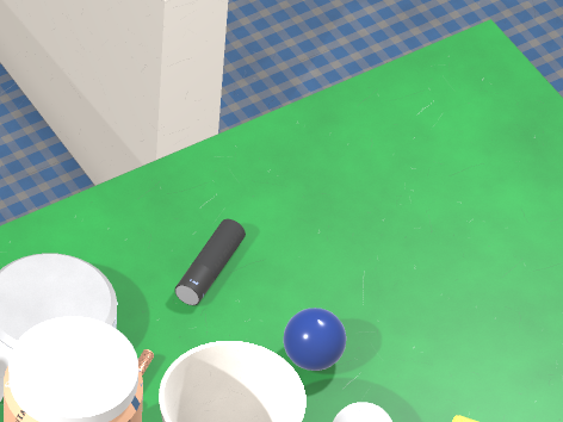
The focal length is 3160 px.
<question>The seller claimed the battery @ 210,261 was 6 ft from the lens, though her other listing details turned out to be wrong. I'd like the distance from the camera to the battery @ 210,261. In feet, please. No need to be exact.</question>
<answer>Roughly 7 ft.</answer>
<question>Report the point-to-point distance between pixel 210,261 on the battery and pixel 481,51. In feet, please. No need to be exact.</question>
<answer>It's about 1 ft.</answer>
